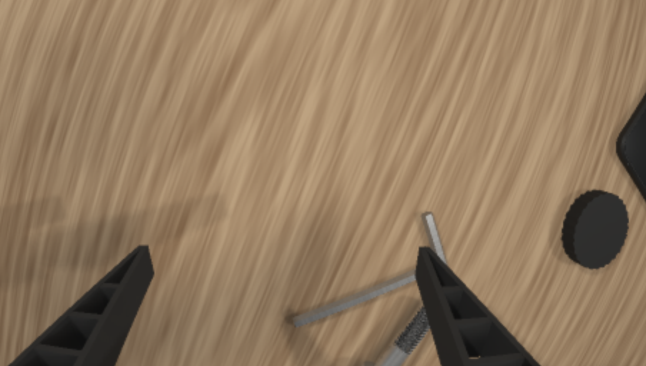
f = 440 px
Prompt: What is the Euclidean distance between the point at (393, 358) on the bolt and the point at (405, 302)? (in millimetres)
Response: 31 mm

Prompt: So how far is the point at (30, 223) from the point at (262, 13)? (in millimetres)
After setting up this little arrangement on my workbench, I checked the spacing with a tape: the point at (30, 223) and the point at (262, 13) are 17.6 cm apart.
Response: 176 mm

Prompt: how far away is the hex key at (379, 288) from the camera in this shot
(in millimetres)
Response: 241 mm

